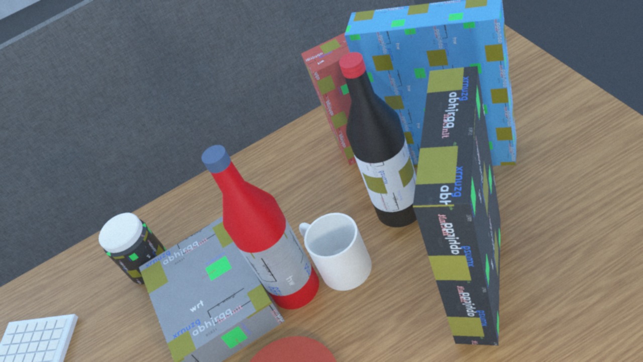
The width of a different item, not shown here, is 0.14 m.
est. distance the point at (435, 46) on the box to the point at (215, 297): 0.47 m.
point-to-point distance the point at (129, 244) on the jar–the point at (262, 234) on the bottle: 0.287 m.
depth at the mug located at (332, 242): 0.956 m.
